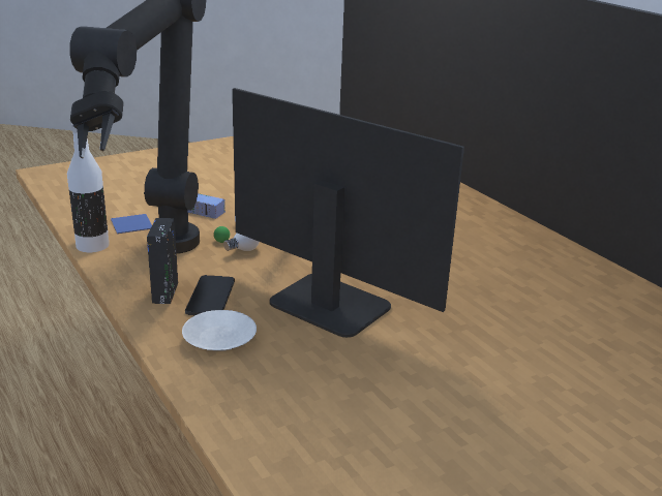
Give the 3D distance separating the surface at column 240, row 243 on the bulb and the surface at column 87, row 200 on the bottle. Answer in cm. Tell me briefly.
Approximately 36 centimetres.
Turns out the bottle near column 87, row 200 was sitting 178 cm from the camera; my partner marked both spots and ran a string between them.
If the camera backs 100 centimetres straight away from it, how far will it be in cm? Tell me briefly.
That would be 278 centimetres.
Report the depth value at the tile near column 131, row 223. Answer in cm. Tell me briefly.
Depth: 198 centimetres.
